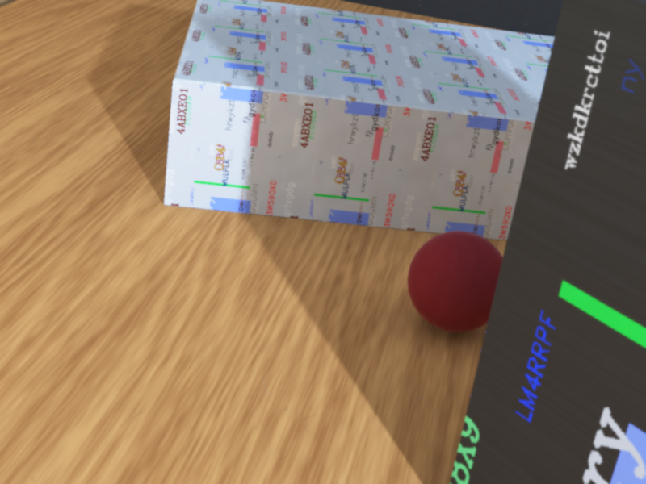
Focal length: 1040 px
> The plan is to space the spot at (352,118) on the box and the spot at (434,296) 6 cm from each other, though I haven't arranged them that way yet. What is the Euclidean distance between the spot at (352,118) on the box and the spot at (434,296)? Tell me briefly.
About 11 cm.
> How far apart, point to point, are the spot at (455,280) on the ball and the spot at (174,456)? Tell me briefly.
approx 12.9 cm
